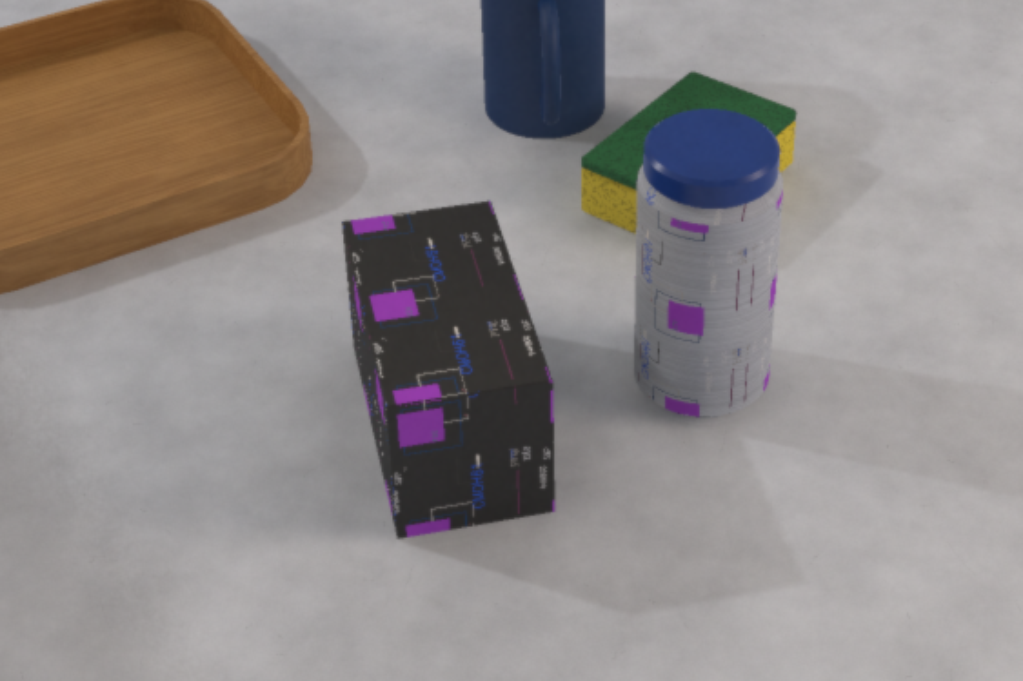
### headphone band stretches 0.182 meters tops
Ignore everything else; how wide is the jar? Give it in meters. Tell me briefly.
0.062 meters wide.

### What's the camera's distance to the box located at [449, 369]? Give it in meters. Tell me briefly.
Somewhere near 0.819 meters.

